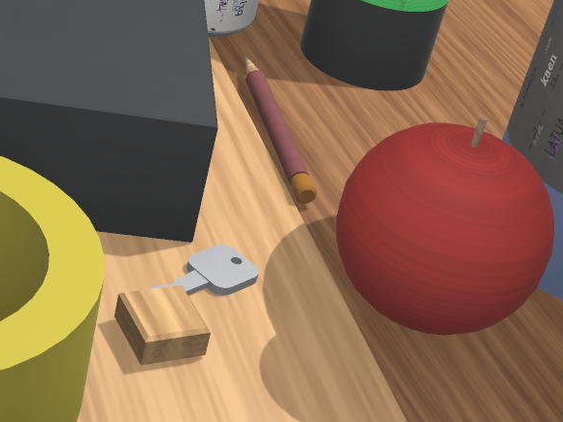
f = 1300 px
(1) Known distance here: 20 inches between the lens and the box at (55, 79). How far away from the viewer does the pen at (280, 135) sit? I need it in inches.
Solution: 23.9 inches
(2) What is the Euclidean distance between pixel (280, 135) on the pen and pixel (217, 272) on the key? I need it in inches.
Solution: 4.3 inches
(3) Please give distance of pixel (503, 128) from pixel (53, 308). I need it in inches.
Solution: 13.9 inches
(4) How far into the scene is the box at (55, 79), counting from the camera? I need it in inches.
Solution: 20 inches
